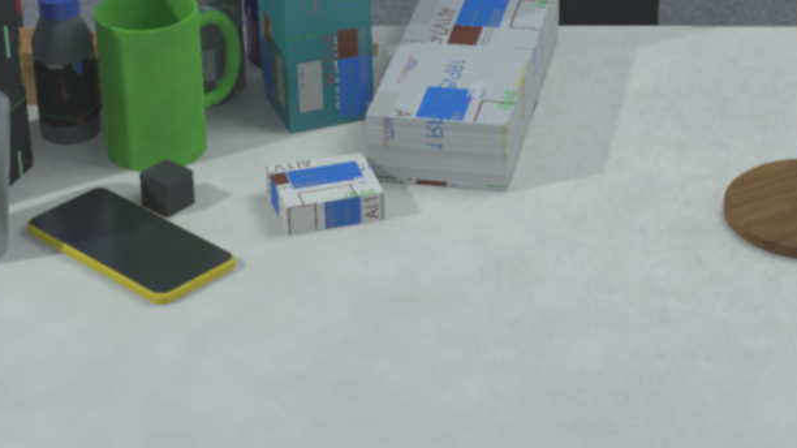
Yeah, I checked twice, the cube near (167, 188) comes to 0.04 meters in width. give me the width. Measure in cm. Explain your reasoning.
Real size ≈ 4.0 cm (your figure)
No estimate is needed, so the answer is 4.0 cm.
